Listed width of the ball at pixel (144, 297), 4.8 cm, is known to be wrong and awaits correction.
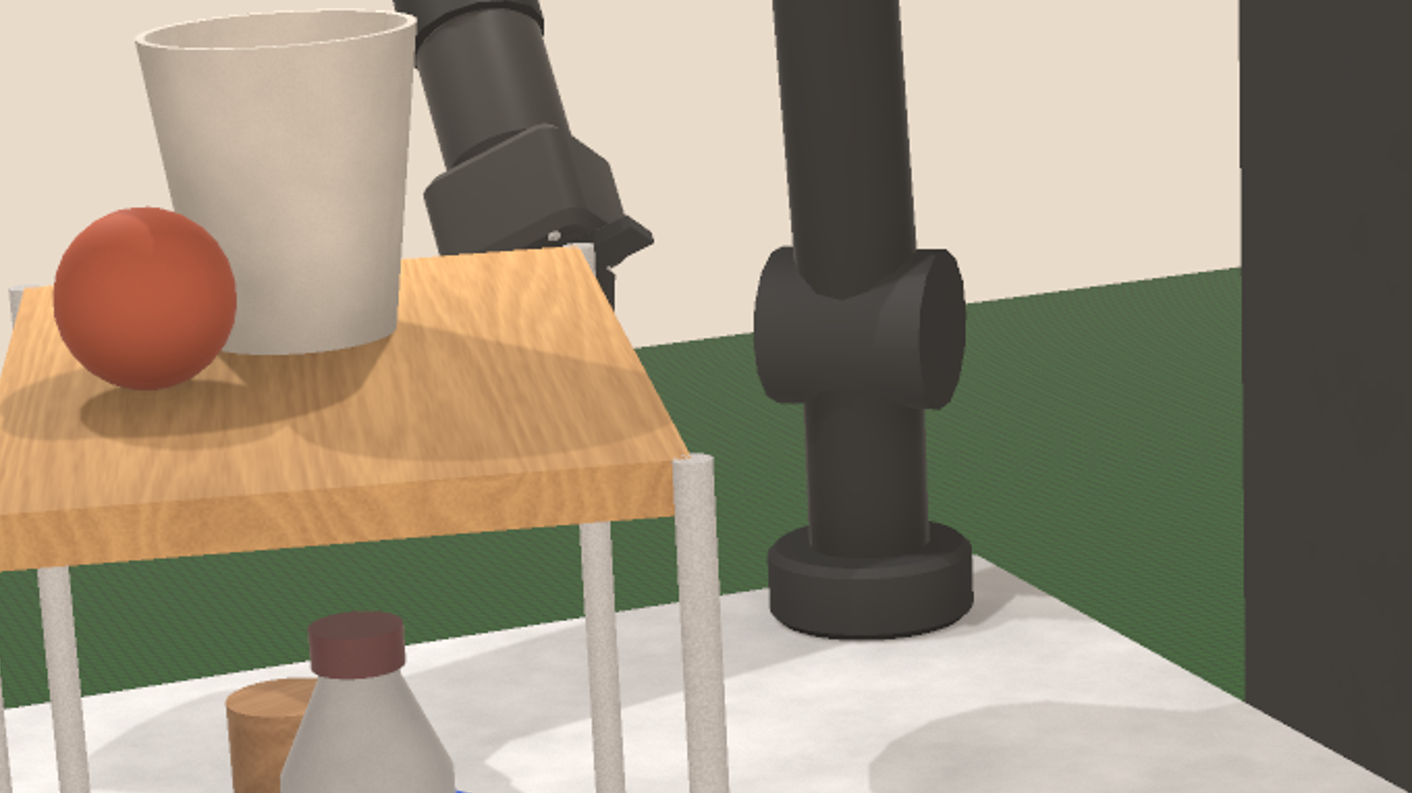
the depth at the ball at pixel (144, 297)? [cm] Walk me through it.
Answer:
Actual span ≈ 5.5 cm
Endpoints: (52, 298), (235, 298)
Apparent span = 235 - 52 = 183 px
Focal length ≈ 3540 px
Depth = focal length · actual span / apparent span = 3540 · 5.5 / 183 = 106.4 cm
